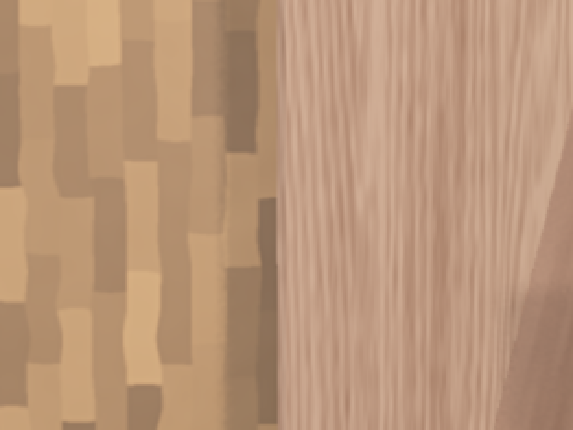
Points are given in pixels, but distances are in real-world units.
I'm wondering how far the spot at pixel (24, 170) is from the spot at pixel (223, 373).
0.413 metres.
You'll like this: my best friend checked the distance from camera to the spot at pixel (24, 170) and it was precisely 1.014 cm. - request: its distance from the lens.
That 1.014 cm doesn't fit this picture. I'd estimate 1.014 metres.
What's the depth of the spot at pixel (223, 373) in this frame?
0.981 metres.
